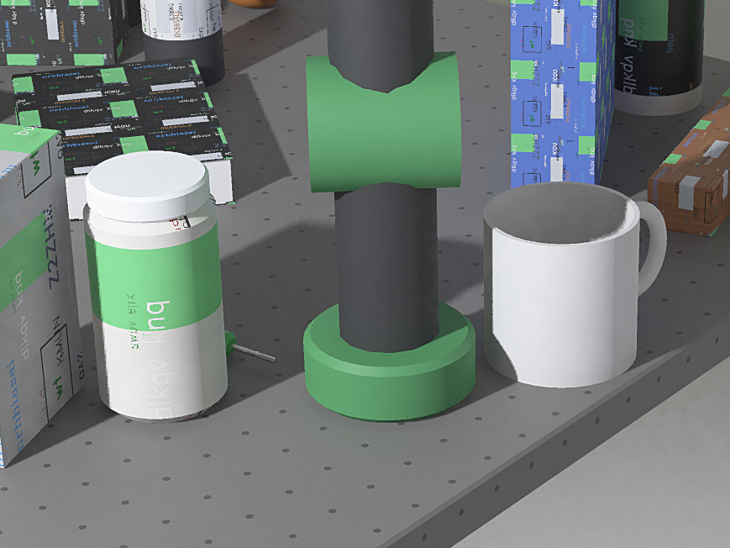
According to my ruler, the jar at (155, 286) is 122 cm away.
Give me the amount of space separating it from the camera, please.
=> 122 cm.
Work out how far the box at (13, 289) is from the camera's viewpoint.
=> It's 121 cm away.
